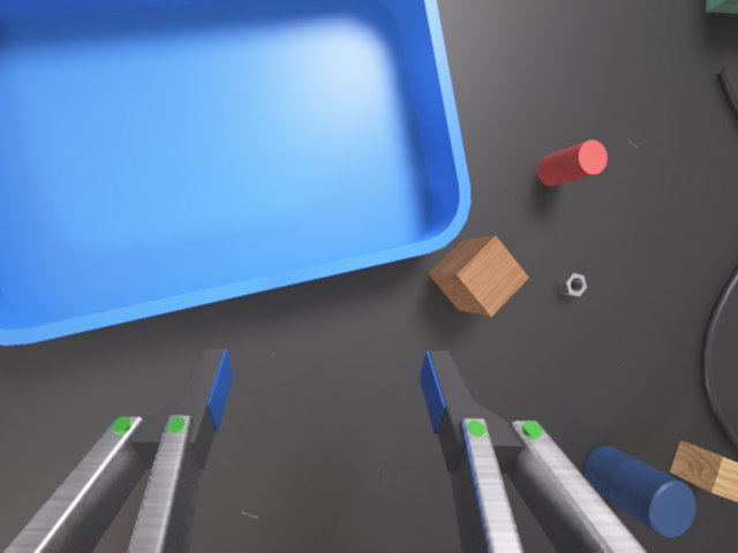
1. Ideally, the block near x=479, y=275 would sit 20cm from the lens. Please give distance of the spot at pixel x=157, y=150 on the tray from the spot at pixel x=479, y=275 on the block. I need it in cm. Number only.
17
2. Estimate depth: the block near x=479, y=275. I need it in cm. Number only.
18
